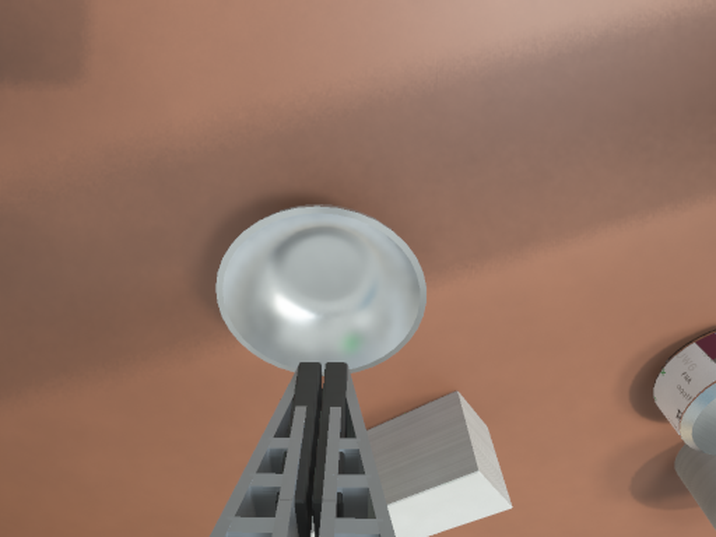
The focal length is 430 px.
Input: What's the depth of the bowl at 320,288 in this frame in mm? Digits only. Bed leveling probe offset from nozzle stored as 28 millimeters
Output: 228
